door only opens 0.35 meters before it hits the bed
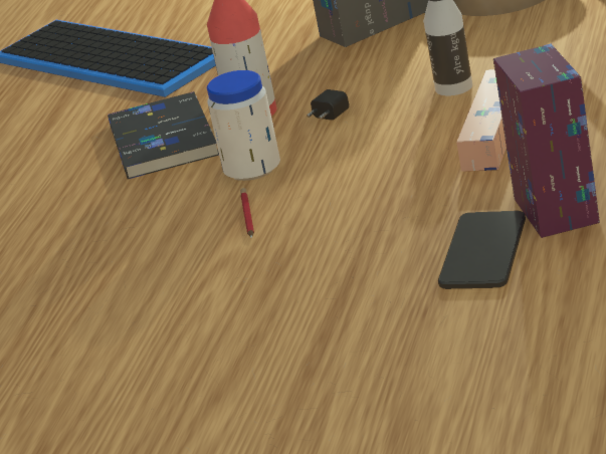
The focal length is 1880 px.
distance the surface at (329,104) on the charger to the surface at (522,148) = 0.42 meters.
